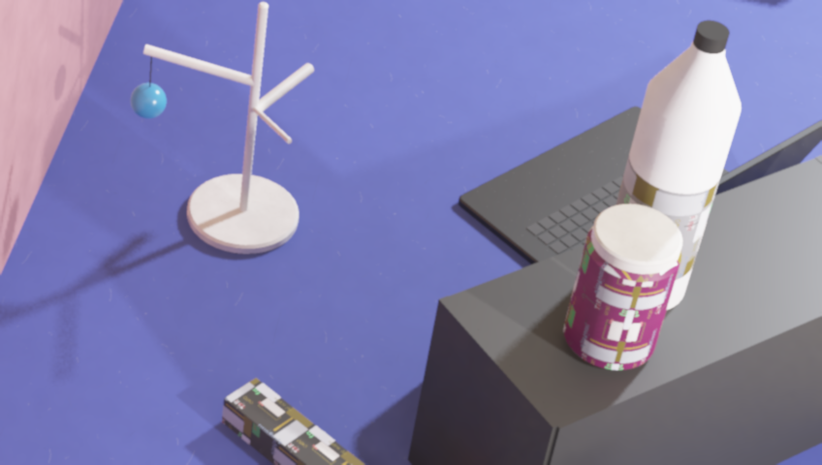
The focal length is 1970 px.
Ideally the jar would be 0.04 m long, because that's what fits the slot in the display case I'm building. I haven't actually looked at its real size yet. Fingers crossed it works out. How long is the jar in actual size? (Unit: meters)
About 0.16 m

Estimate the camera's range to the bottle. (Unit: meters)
About 1.79 m

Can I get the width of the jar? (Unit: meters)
About 0.09 m

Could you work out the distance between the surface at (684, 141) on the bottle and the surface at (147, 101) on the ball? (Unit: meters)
About 0.67 m

